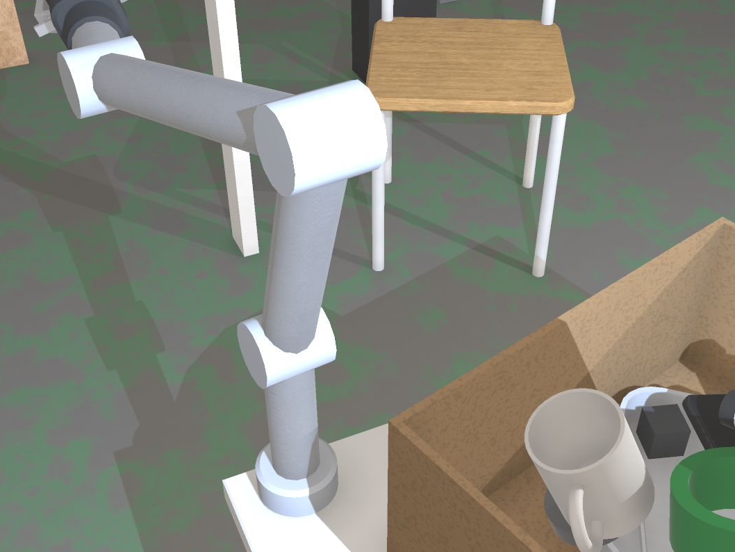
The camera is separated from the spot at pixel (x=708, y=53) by 3.15m.
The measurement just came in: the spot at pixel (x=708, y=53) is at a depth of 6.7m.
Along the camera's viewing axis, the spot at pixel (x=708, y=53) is 6.7m out.
